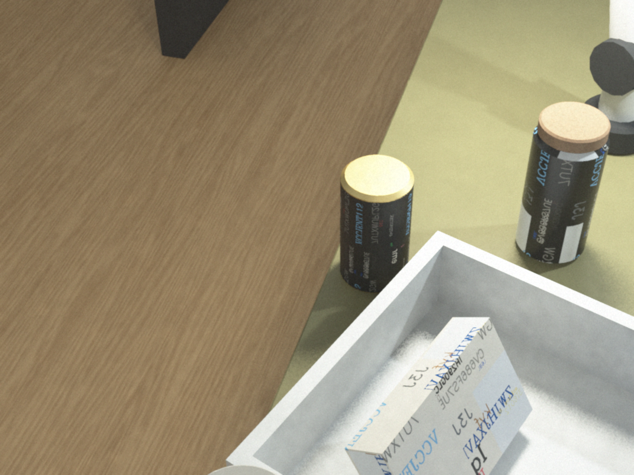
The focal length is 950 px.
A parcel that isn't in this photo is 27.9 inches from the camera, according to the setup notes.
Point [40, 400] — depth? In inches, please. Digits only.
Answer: 68.2
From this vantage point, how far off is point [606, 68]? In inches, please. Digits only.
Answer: 39.7
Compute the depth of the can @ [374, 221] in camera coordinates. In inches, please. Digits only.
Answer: 33
